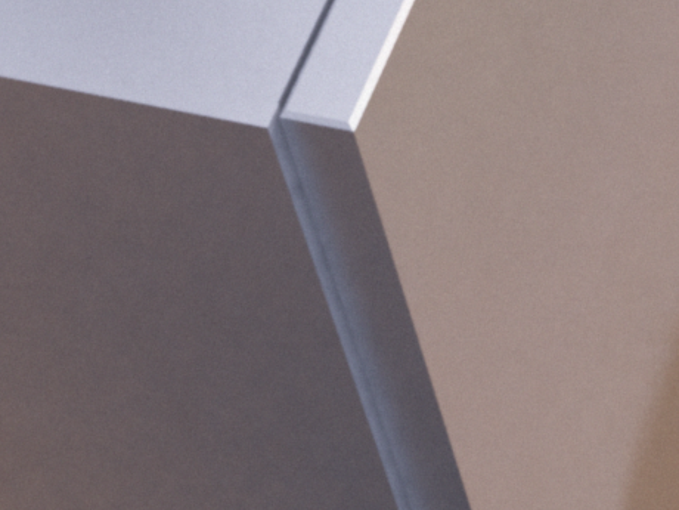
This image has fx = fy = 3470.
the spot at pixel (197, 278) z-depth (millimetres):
651
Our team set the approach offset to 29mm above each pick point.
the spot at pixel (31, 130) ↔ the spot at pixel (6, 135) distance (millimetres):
7
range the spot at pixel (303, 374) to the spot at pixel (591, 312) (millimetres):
100
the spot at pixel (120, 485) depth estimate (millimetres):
737
